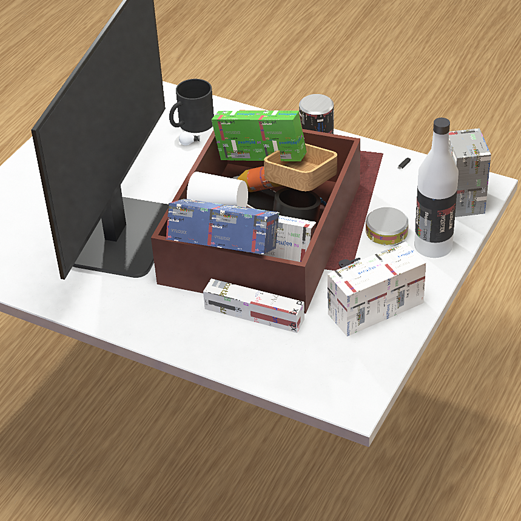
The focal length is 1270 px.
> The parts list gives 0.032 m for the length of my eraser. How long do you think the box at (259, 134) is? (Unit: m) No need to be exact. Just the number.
0.2
